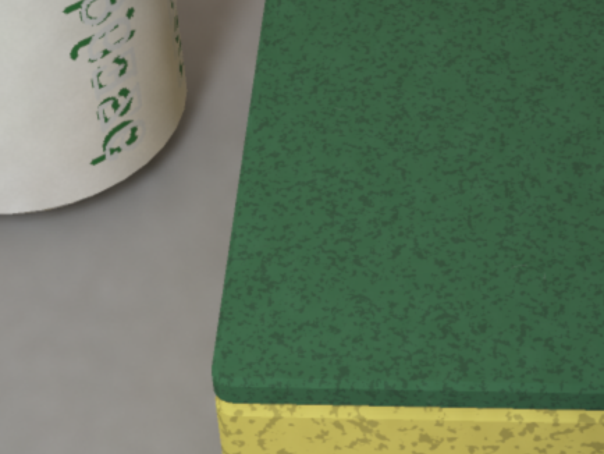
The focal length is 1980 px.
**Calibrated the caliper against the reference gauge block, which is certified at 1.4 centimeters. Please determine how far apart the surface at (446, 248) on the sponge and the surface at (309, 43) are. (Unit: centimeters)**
The distance is about 5.8 centimeters.

